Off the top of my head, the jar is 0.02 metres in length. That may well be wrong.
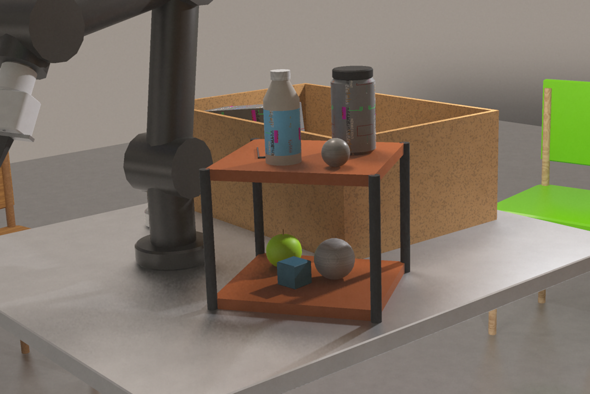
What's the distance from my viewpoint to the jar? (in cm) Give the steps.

Physical size ≈ 13.7 cm
Edges: (352, 66), (354, 155)
Apparent size = √((354 - 352)² + (155 - 66)²) = 89 px
Focal length ≈ 980 px
Depth = focal length · physical size / apparent size = 980 · 13.7 / 89 = 150.9 cm
